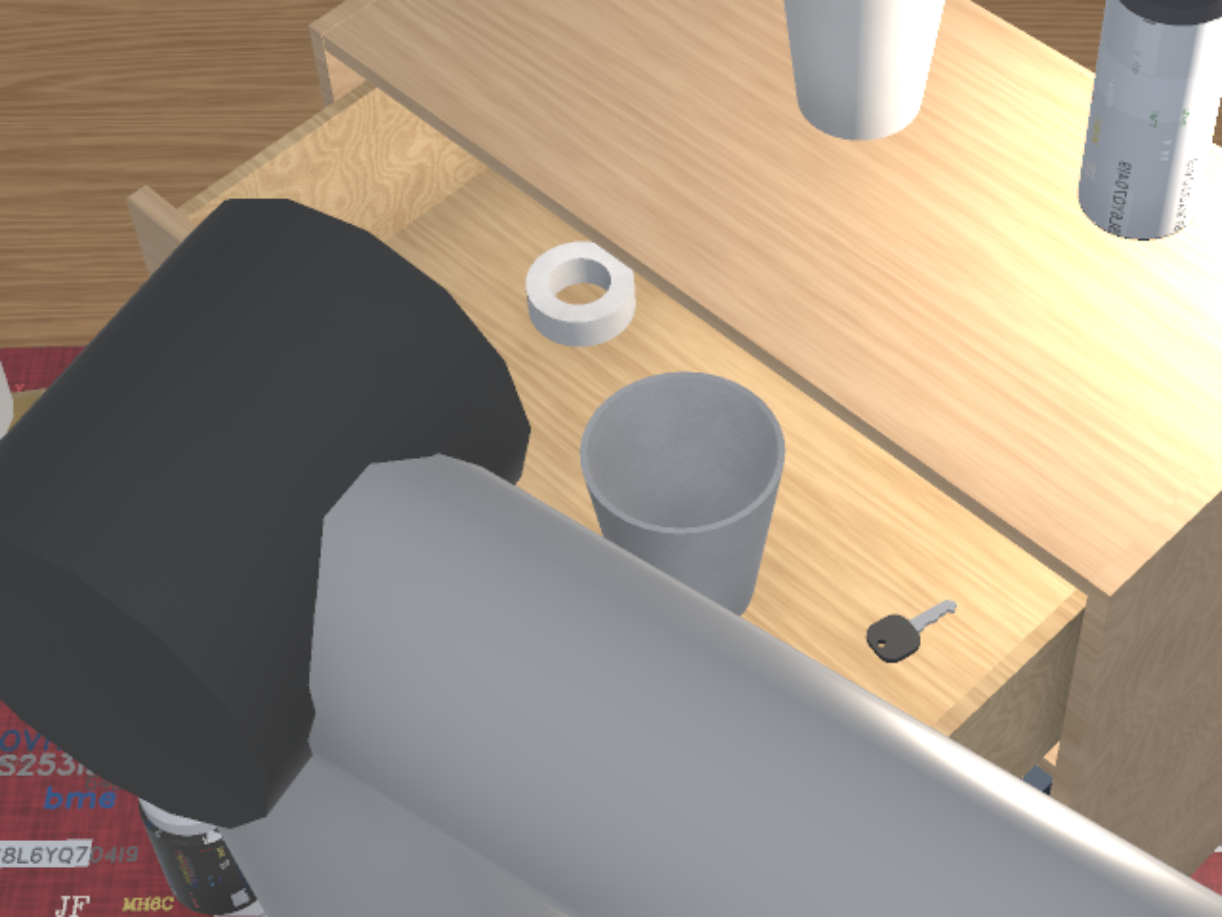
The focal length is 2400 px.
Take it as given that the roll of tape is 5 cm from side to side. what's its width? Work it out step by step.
Real span ≈ 5.0 cm (as stated)
Answer: 5.0 cm
